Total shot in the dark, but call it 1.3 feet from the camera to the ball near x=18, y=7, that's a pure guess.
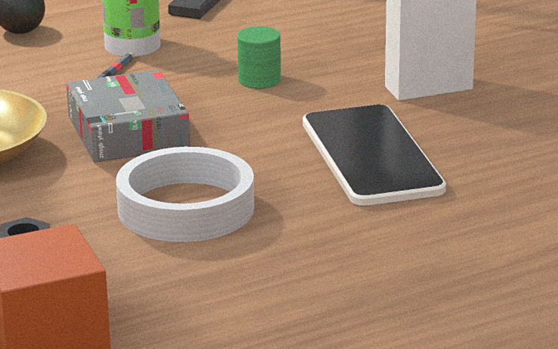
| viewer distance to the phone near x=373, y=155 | 4.3 feet |
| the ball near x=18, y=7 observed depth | 5 feet |
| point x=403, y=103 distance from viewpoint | 4.6 feet |
